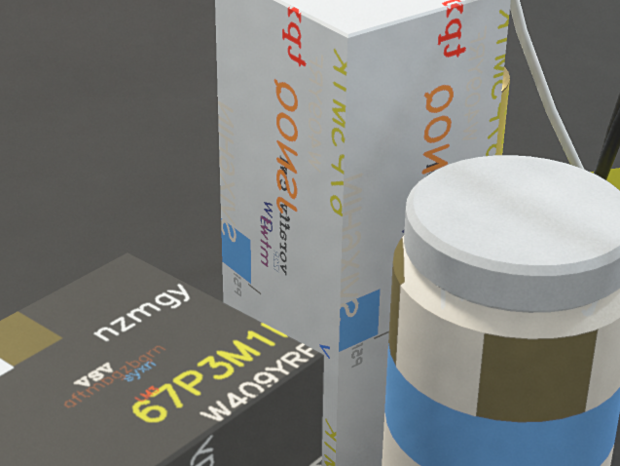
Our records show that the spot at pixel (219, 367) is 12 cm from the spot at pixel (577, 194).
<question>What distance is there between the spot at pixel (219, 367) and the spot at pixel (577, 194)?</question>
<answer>12 cm</answer>
